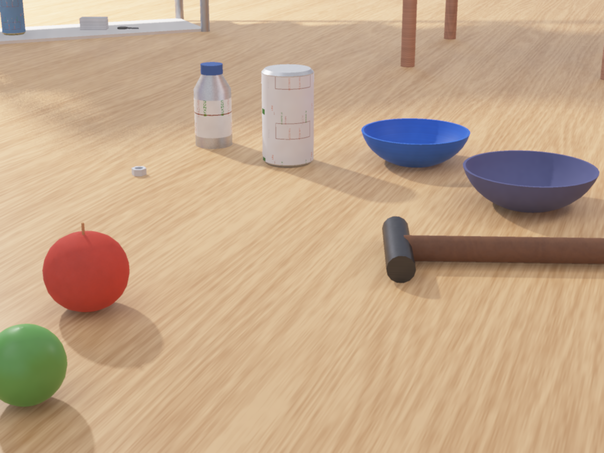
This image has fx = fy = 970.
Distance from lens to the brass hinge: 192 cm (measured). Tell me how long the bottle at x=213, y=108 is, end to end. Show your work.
Depth ≈ 130.9 cm
Opposite edges: (211, 62), (214, 148)
Apparent size = √((214 − 211)² + (148 − 62)²) = 86 px
Physical size = depth × apparent size ÷ focal length = 130.9 × 86 ÷ 970 = 11.6 cm
